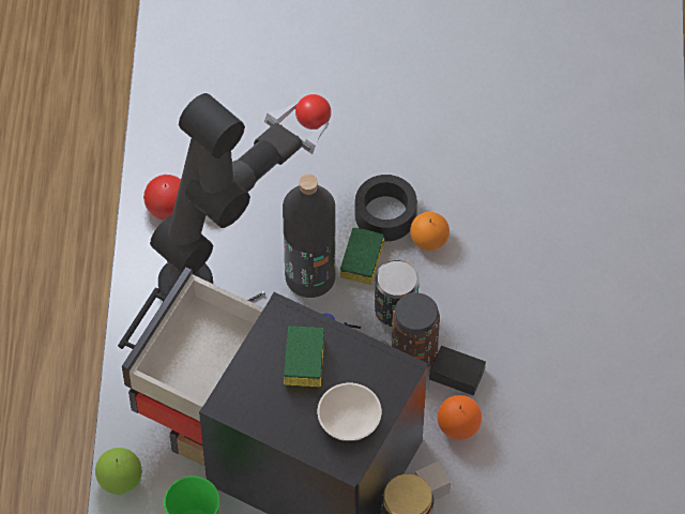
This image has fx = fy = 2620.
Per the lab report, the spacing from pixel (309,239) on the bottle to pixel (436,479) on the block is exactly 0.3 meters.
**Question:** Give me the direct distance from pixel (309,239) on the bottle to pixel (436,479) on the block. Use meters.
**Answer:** Straight line: 0.3 meters.

